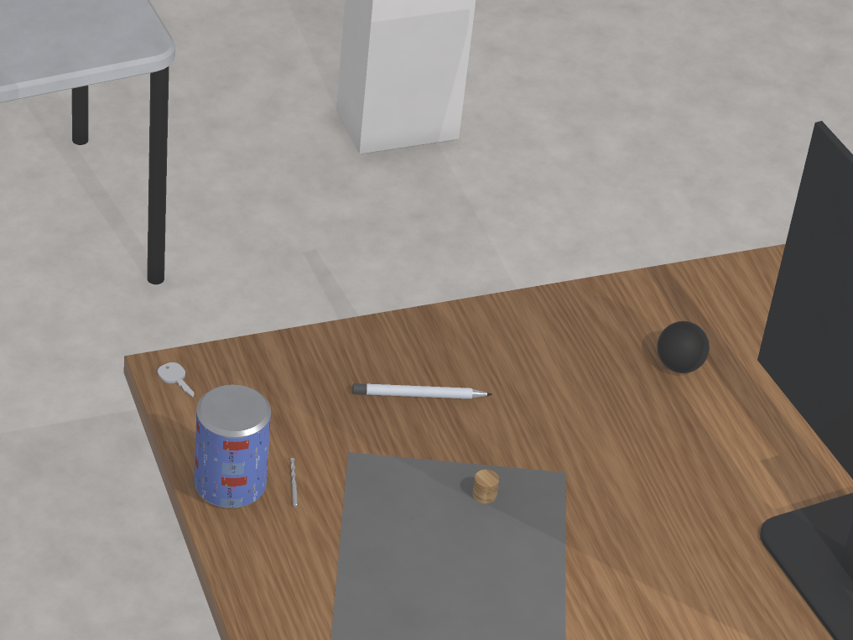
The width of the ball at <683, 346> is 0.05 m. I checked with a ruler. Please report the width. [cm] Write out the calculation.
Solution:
Real size ≈ 5.0 cm (your figure)
There's nothing to calculate: the width is 5.0 cm.
